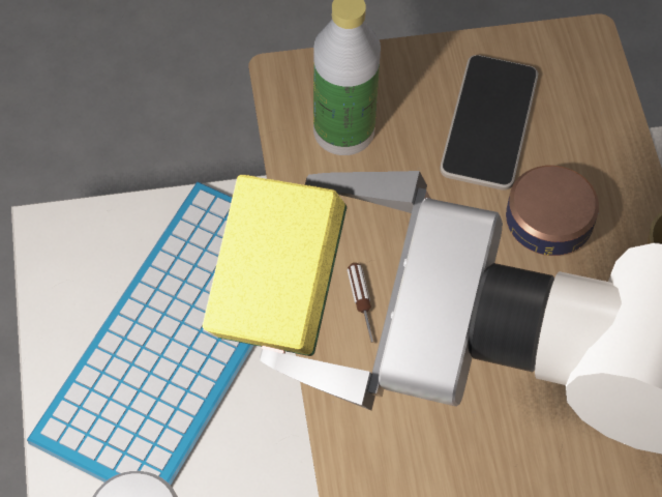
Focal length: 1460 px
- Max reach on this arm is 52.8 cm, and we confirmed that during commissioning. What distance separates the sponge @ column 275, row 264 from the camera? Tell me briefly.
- Depth: 93.5 cm.
